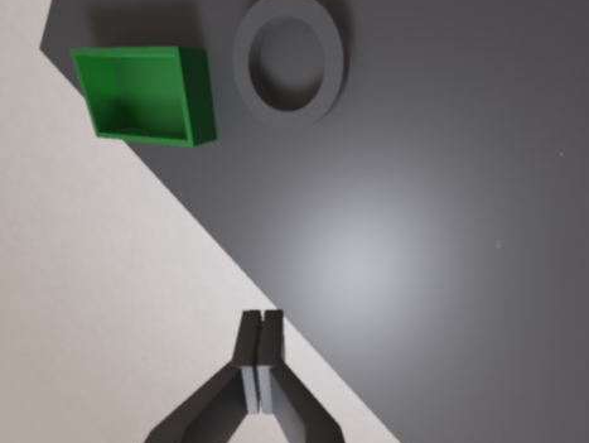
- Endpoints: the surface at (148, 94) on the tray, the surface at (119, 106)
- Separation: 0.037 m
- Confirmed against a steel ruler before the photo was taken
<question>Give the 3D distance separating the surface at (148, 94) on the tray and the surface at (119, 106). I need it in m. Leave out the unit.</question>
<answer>0.037</answer>
